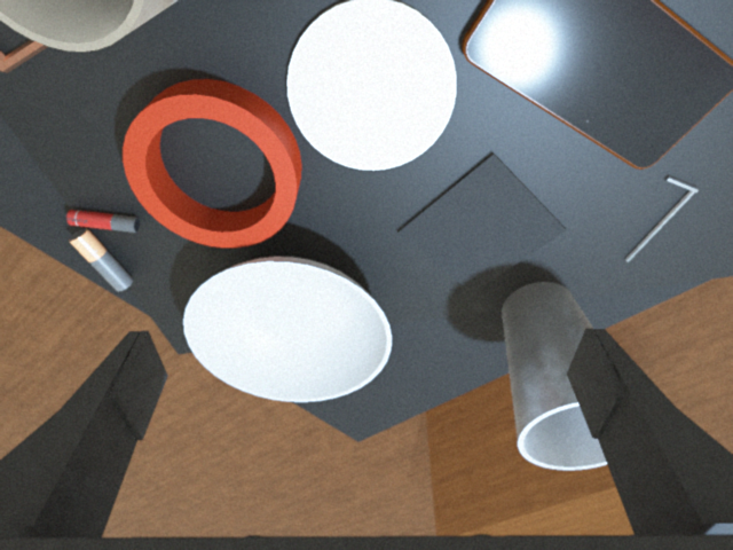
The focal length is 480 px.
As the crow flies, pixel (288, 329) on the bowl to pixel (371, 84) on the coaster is 21.1cm.
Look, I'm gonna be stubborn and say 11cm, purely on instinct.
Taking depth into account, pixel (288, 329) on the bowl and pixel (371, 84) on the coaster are 21.1cm apart.
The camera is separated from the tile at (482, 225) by 32.4cm.
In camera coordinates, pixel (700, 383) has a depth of 185.4cm.
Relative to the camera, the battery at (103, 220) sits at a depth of 32cm.
